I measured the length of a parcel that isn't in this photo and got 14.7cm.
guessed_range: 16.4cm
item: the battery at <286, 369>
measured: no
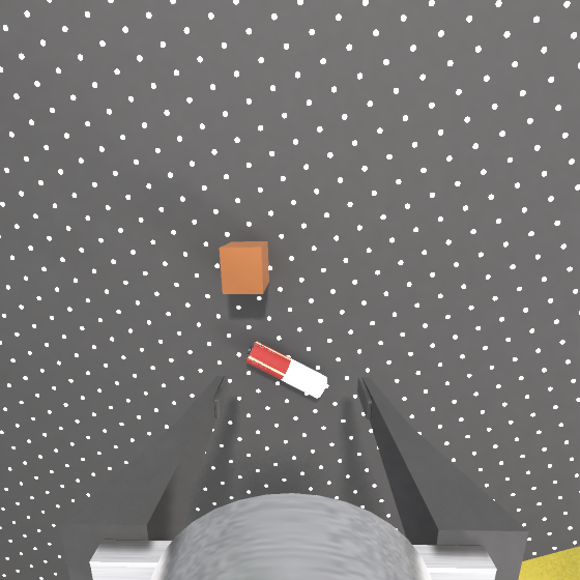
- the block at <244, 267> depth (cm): 16.4
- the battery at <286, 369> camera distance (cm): 19.3
